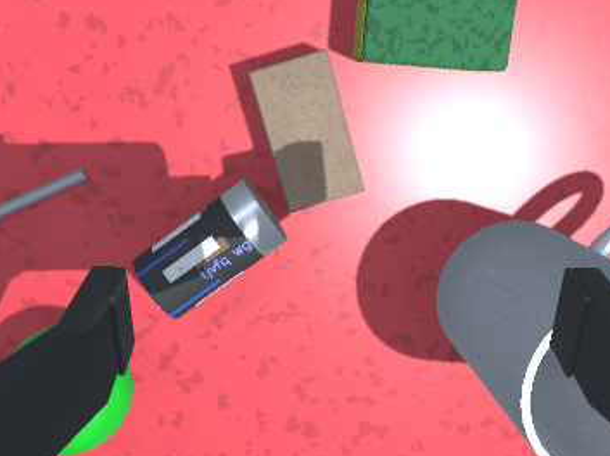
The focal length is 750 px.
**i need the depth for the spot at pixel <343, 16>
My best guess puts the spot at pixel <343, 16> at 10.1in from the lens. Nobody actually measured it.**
13.1in

